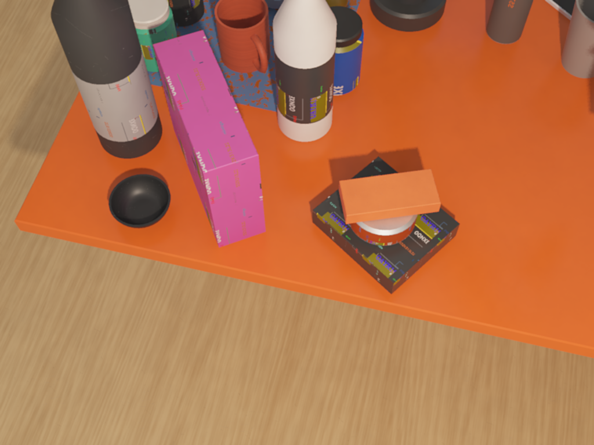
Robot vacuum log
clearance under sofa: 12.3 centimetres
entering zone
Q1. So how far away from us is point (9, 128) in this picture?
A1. The scene depth at point (9, 128) is 186 centimetres.

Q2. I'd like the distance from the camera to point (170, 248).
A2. Measured from the camera, point (170, 248) is 97.1 centimetres away.

